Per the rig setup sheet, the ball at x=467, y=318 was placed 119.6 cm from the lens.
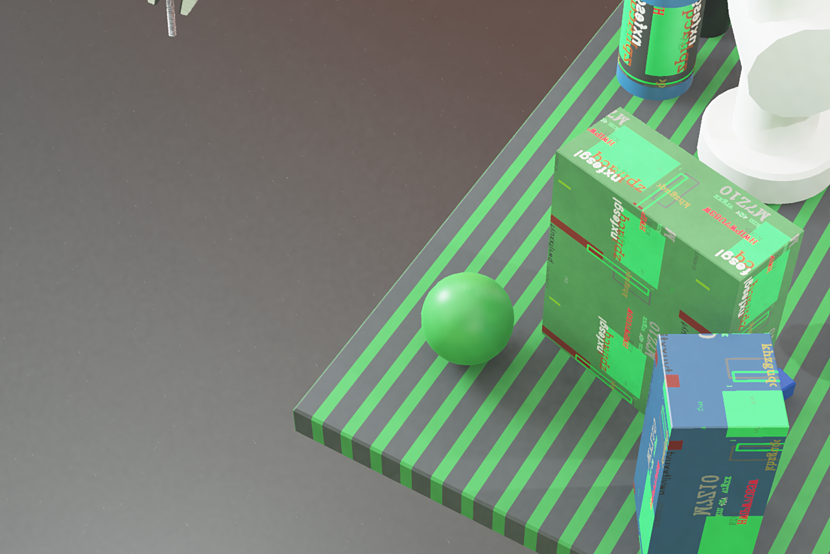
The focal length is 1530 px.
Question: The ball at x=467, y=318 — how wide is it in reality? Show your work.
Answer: Depth: about 119.6 cm (your figure)
Opposite edges: (421, 318), (513, 318)
Size in pixels = 513 - 421 = 92 px
Real size = depth * size in pixels / focal length = 119.6 * 92 / 1530 = 7.2 cm
